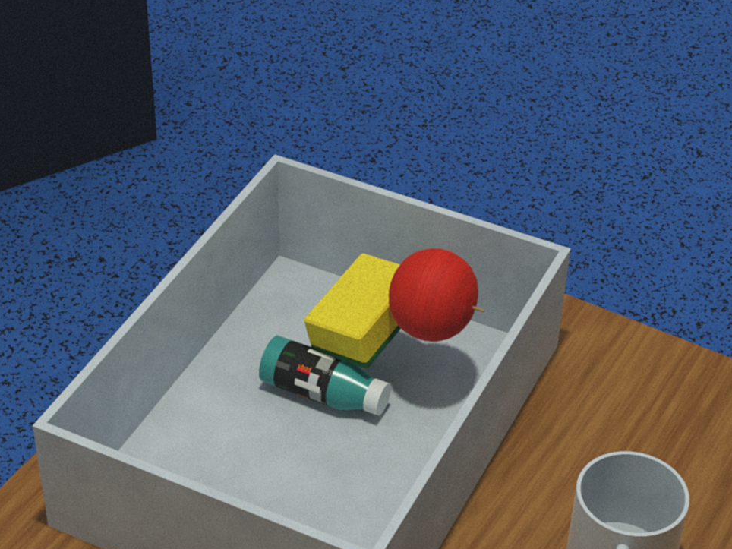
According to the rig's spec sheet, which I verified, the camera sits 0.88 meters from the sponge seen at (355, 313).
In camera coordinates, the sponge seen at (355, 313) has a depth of 0.88 meters.
